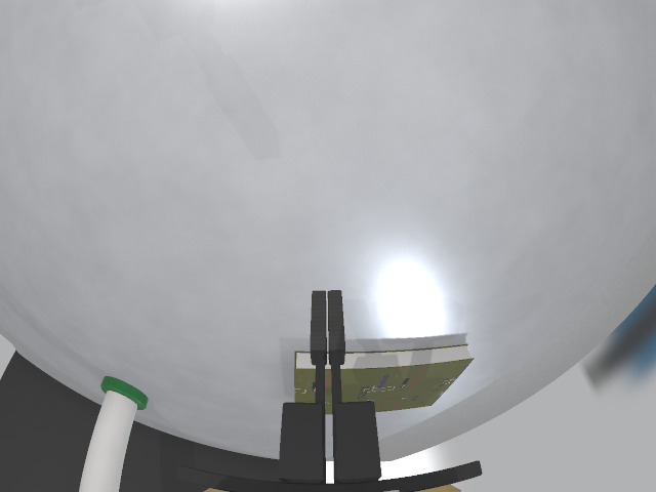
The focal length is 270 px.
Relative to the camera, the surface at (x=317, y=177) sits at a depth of 15 cm.
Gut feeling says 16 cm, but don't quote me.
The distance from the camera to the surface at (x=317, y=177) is 15 cm.
